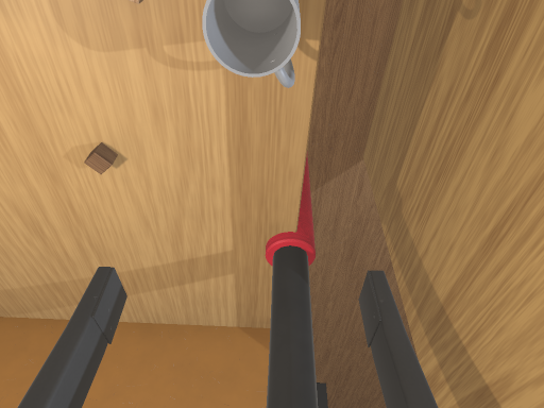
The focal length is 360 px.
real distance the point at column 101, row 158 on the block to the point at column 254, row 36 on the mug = 10.6 inches.
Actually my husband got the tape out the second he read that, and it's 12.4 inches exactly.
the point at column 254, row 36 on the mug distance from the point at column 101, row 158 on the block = 12.4 inches.
